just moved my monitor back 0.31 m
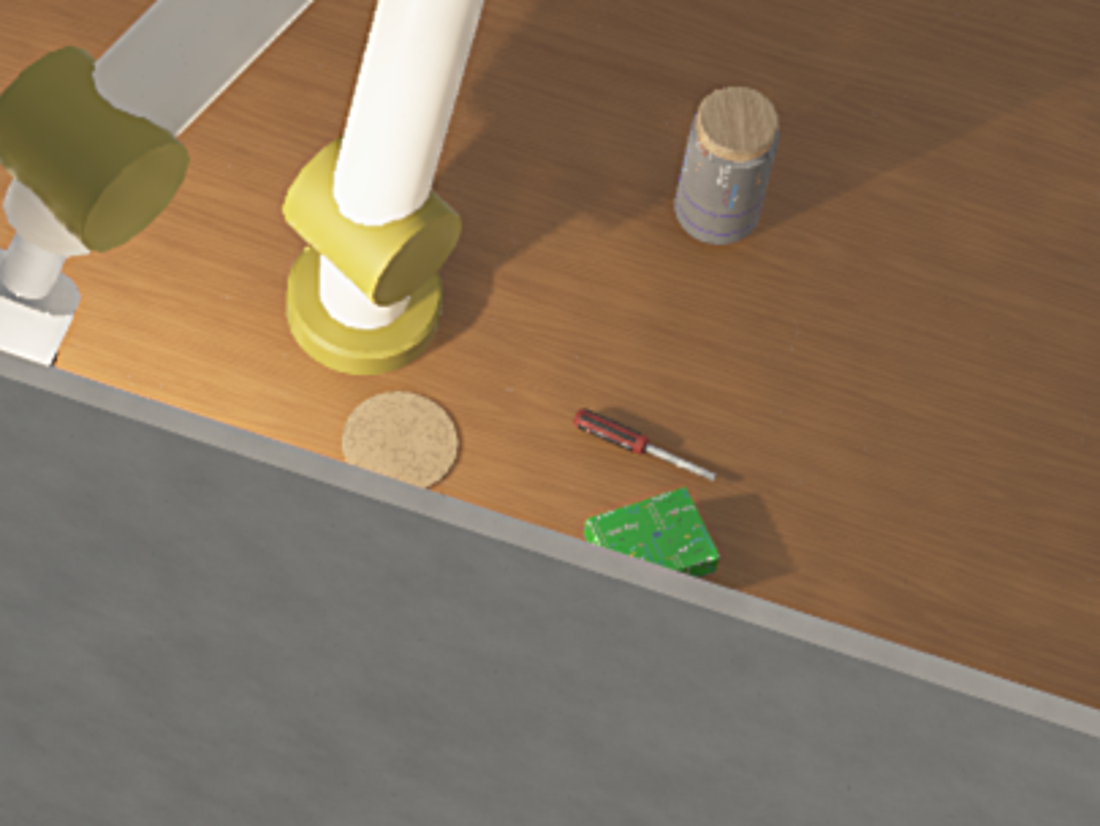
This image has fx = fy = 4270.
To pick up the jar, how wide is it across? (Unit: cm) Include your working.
Distance from the camera ~ 364.0 cm
Opposite edges: (684, 154), (769, 175)
Size in the image = sqrt((769 - 684)**2 + (175 - 154)**2) = 88 px
Physical size = distance from the camera * size in the image / focal length = 364.0 * 88 / 4270 = 7.5 cm
